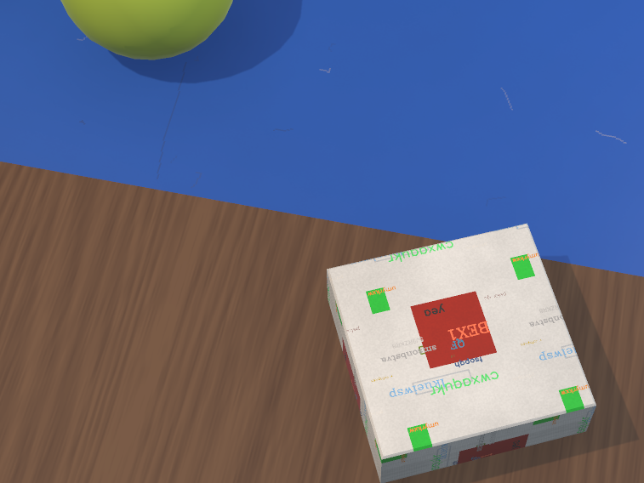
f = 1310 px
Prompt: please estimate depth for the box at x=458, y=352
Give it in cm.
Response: 48.4

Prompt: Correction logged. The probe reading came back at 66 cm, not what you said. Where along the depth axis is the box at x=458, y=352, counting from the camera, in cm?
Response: 66

